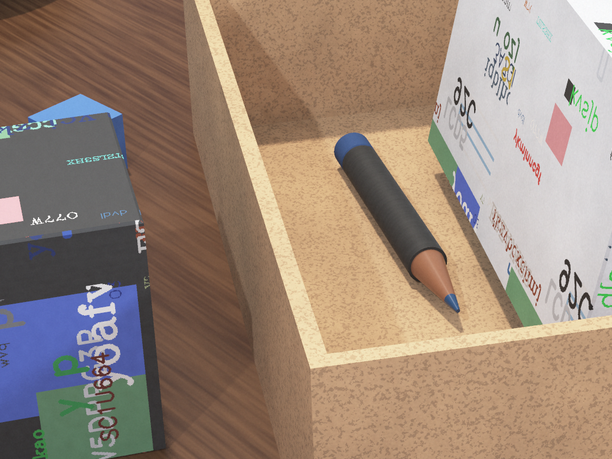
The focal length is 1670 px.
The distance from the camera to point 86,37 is 29 inches.
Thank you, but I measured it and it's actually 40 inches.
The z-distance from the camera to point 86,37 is 40 inches.
